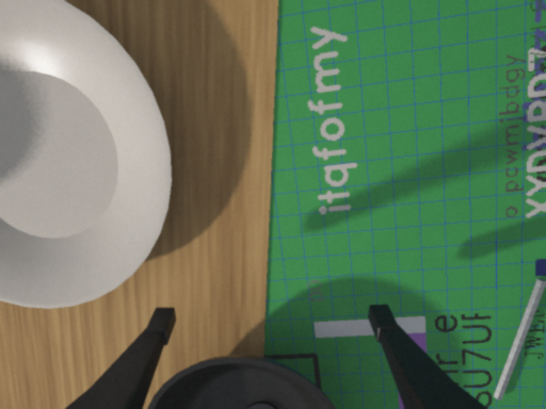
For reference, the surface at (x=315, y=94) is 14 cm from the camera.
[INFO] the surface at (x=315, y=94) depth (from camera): 14 cm
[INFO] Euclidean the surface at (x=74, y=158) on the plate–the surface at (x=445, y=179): 15 cm
